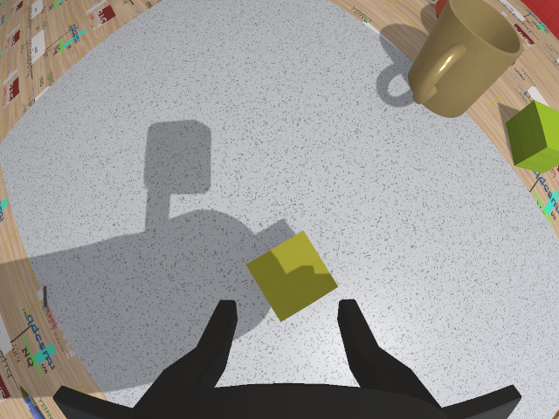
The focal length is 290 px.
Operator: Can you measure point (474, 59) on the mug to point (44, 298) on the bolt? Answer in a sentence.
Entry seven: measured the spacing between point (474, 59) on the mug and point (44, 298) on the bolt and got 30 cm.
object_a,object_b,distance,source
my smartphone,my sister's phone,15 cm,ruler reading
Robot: Taking depth into account, point (474, 59) on the mug and point (44, 298) on the bolt are 30 cm apart.
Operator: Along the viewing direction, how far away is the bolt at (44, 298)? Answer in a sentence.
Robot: The distance between the lens and the bolt at (44, 298) is 14.1 cm.
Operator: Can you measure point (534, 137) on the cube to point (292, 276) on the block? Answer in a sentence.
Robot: The Euclidean distance from point (534, 137) on the cube to point (292, 276) on the block measures 19 cm.
